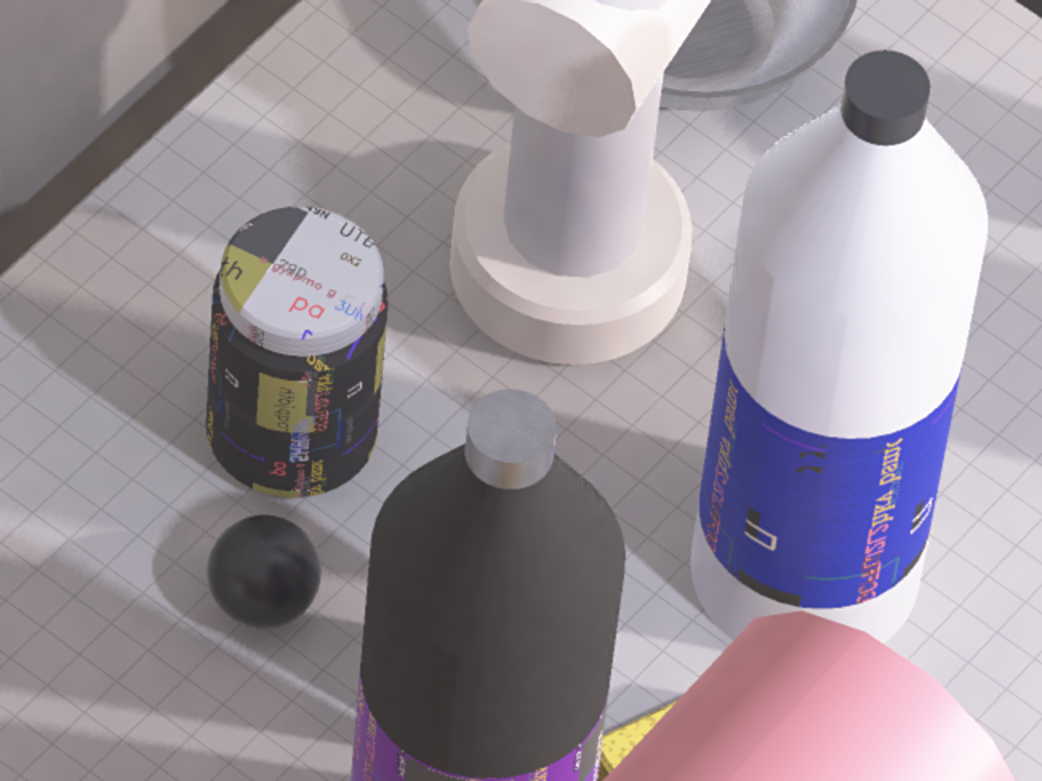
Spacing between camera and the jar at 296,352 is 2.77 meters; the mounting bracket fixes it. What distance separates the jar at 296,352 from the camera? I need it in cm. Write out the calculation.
Depth ≈ 277.0 cm (from the question)
So the depth is 277.0 cm.
